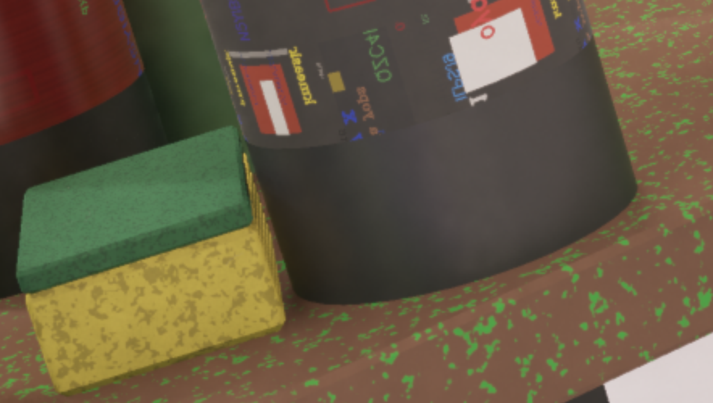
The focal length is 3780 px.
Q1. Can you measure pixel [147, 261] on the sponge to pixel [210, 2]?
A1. about 63 millimeters

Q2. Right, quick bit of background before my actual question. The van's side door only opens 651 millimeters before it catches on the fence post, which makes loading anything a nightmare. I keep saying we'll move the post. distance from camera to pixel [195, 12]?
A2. about 1042 millimeters

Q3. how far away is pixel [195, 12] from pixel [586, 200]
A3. about 188 millimeters

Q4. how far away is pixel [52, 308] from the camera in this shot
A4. about 885 millimeters

